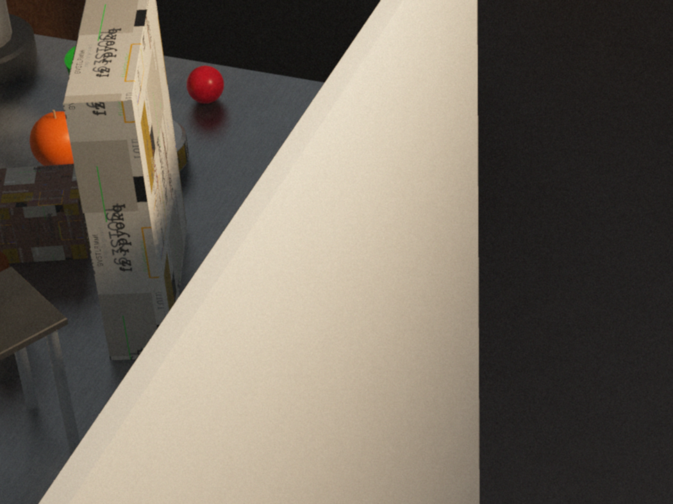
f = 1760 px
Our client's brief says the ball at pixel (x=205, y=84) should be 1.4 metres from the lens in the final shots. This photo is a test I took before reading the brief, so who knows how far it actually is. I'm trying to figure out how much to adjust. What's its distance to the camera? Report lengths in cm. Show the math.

True span ≈ 4.2 cm
Edge pixels: (186, 84), (224, 84)
Span in pixels = 224 - 186 = 38 px
Depth = focal length * true span / span in pixels = 1760 * 4.2 / 38 = 194.5 cm
